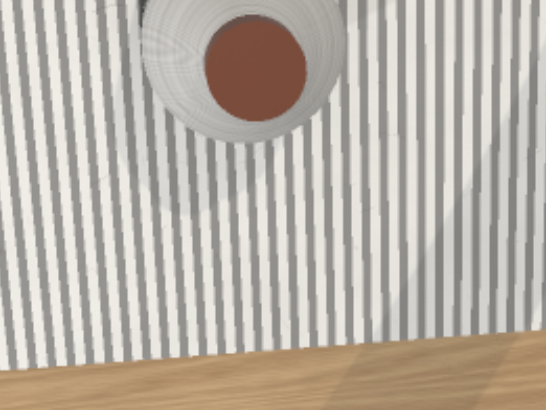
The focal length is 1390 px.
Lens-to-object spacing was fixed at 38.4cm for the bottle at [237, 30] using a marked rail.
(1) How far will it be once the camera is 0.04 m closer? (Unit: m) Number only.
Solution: 0.344
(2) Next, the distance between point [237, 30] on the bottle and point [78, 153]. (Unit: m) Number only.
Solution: 0.17
